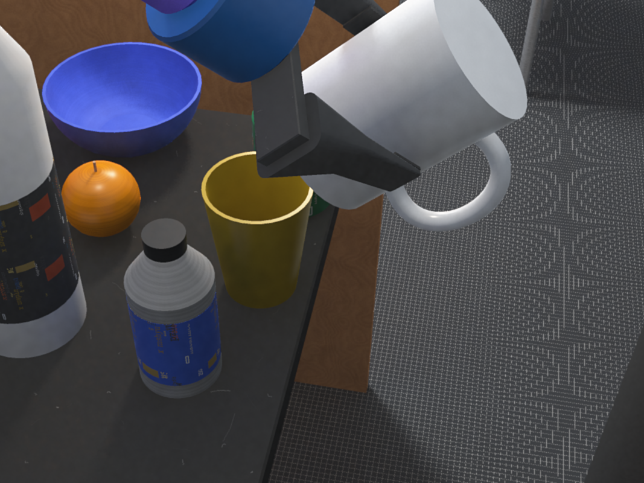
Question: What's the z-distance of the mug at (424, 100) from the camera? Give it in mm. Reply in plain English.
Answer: Depth: 412 millimeters.

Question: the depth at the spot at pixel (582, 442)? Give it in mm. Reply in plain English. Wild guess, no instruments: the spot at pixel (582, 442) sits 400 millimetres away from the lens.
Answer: Depth: 1622 millimeters.

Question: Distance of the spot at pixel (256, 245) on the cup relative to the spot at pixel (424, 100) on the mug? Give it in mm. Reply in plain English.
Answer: Straight line: 326 millimeters.

